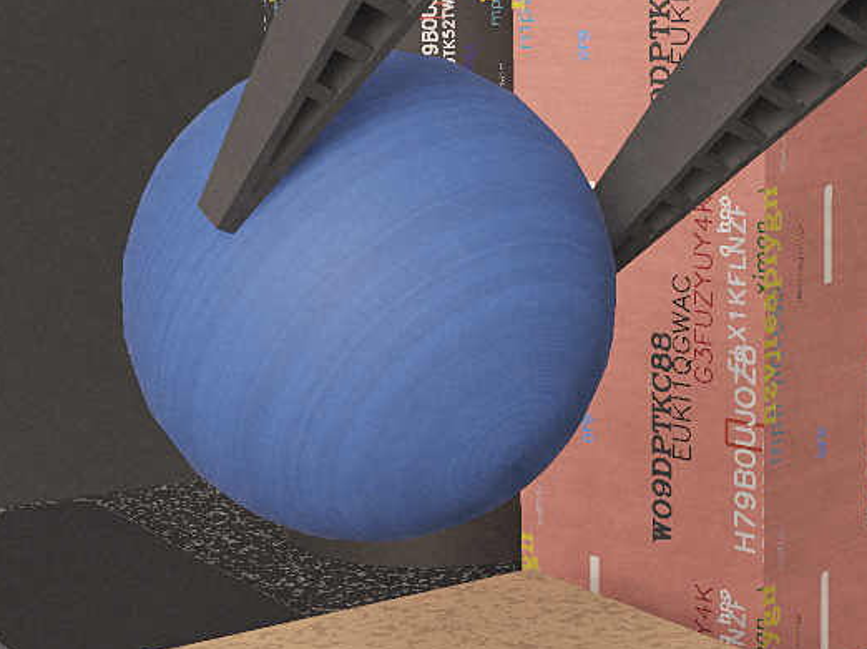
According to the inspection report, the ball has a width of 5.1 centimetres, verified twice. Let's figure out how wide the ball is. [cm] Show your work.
Physical size = 5.1 cm (your figure)
No estimate is needed, so the answer is 5.1 cm.
